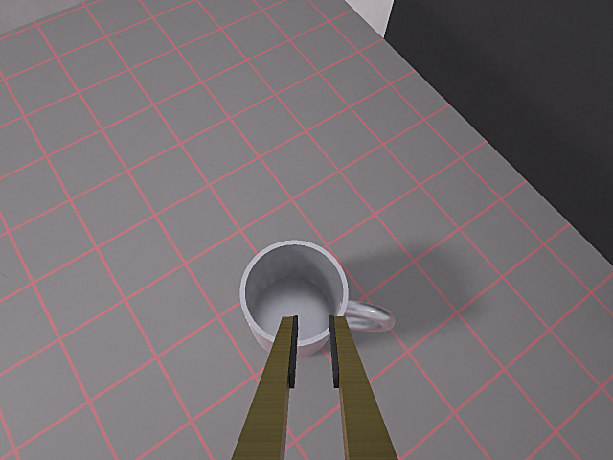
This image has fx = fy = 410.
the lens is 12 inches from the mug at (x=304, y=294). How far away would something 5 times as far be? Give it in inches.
60

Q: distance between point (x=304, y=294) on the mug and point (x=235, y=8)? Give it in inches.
12.2

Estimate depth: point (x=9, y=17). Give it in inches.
18.4

